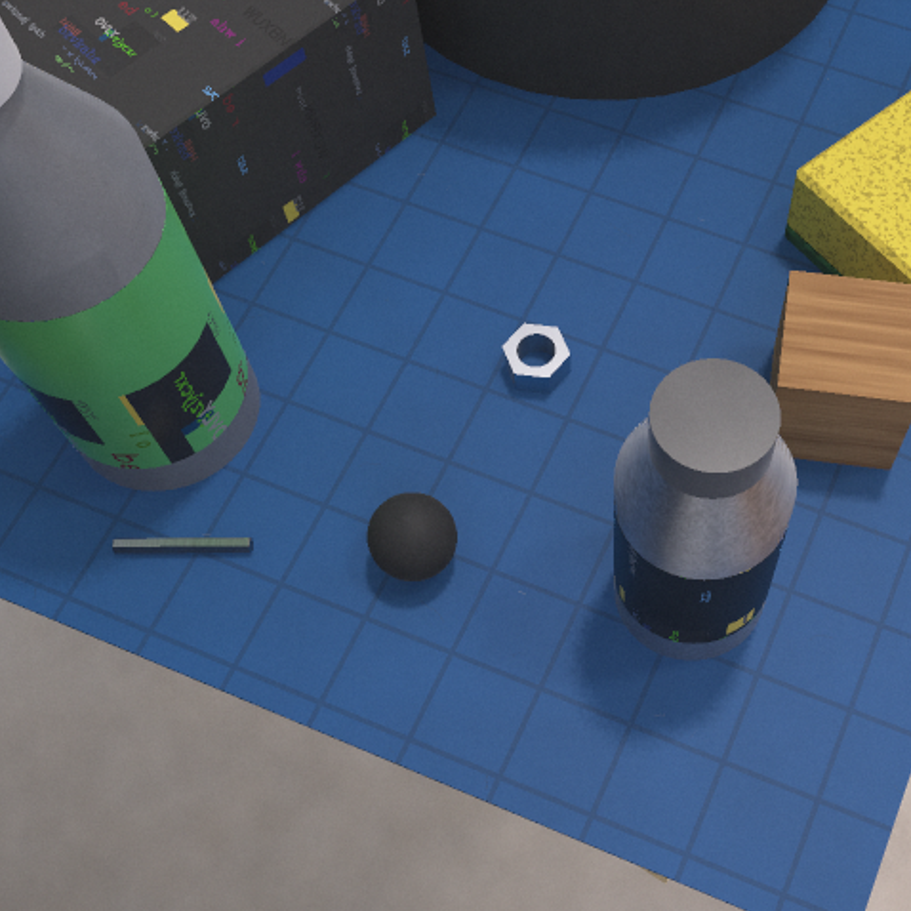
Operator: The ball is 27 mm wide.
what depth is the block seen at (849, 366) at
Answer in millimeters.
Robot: Depth: 390 mm.
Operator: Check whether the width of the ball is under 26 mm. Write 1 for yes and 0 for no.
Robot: 0
